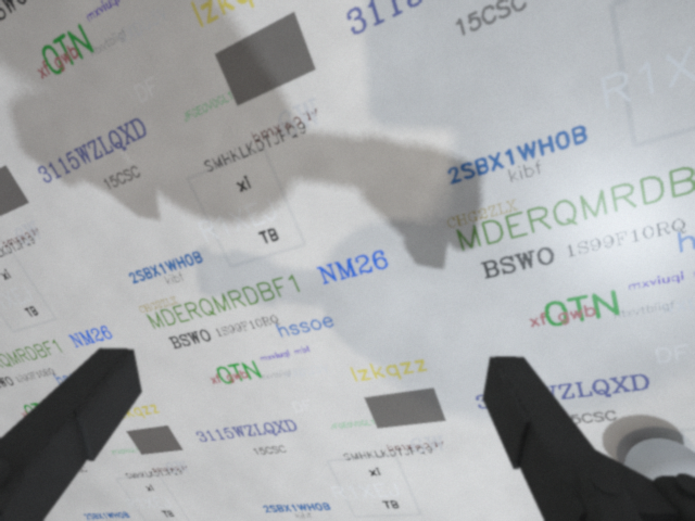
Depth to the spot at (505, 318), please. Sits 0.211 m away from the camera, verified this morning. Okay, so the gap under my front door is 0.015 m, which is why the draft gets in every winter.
No need to estimate: it's 0.211 m.
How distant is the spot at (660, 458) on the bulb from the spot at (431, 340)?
Straight line: 0.117 m.
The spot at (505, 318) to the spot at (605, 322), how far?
0.045 m
